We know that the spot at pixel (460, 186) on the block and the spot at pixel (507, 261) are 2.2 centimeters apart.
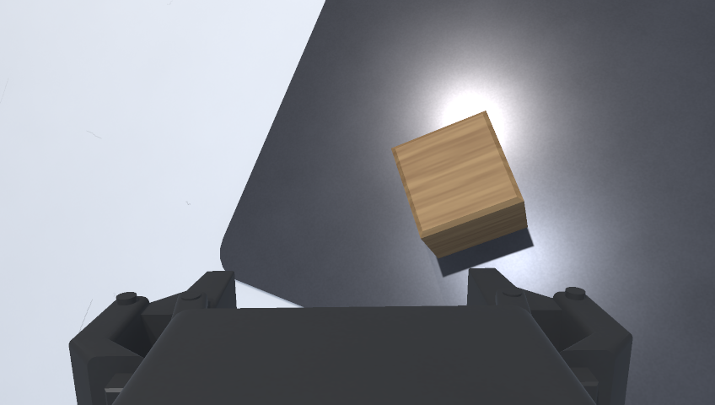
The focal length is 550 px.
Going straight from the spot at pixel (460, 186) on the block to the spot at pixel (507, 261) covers 2.2 centimeters.
